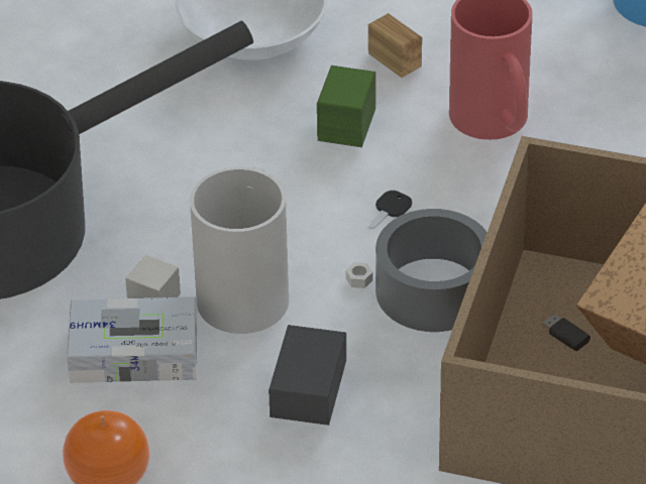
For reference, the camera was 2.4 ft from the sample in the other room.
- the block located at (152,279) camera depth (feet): 7
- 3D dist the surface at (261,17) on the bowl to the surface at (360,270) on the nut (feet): 1
